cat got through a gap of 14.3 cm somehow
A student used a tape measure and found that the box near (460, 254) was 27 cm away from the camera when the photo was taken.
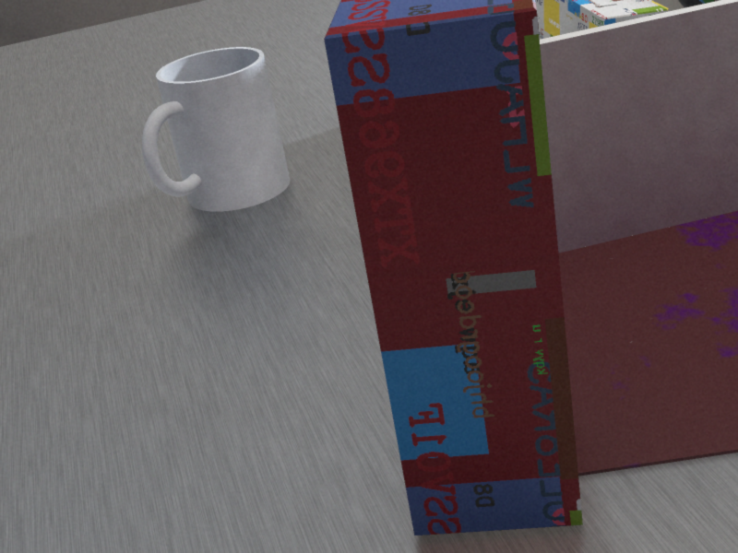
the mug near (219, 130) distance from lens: 53.2 cm
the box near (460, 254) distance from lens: 27 cm
